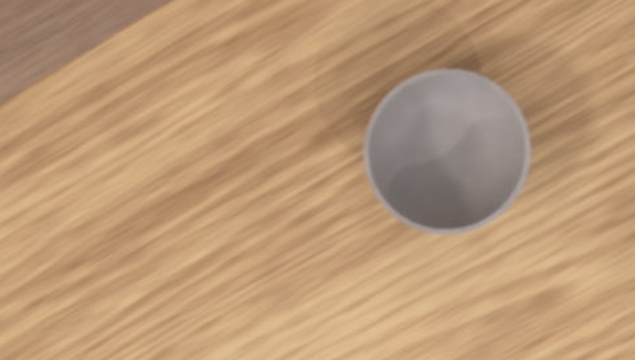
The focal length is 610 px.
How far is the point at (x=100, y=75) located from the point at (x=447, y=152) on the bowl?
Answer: 21.6 cm
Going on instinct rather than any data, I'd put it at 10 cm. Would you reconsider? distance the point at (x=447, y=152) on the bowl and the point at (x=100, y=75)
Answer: 21.6 cm
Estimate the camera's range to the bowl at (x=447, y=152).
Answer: 36.2 cm
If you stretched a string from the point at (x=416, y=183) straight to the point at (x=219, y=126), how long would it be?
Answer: 12.5 cm
